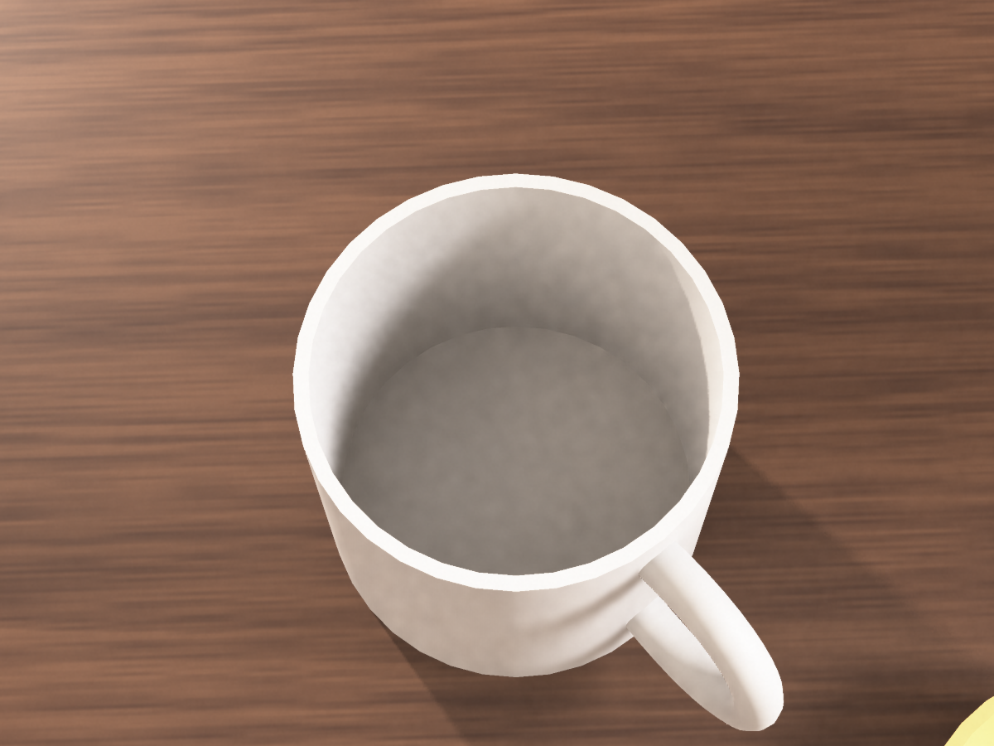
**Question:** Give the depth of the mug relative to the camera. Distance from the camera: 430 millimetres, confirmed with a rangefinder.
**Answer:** No need to estimate: it's 430 millimetres.

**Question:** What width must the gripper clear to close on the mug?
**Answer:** 79 millimetres wide.

